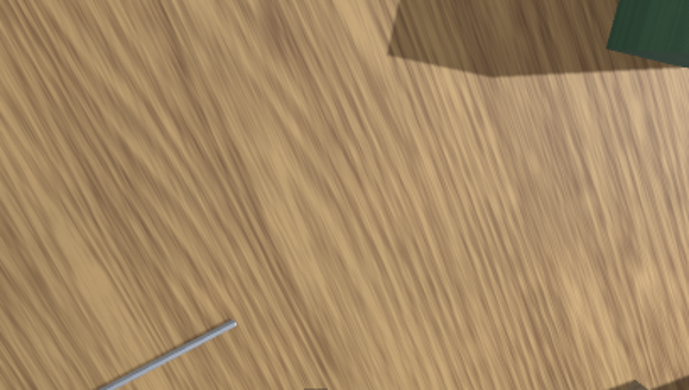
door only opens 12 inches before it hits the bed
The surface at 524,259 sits 11.2 inches from the camera.
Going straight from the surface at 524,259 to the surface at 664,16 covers 4.4 inches.
